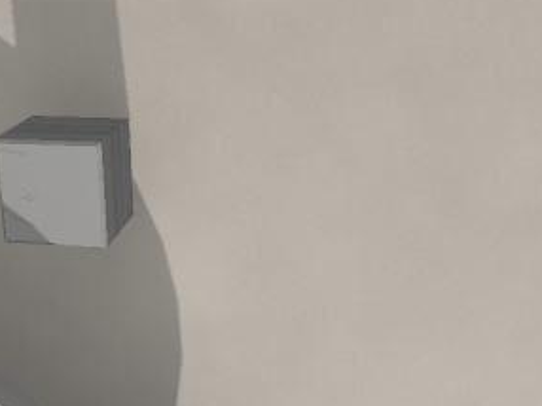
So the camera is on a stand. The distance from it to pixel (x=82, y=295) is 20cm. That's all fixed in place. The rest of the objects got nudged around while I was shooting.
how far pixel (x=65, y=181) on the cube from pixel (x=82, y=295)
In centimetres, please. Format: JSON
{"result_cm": 4}
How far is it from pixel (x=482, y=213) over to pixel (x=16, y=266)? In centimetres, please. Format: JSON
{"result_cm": 10.2}
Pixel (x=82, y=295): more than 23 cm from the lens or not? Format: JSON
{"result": false}
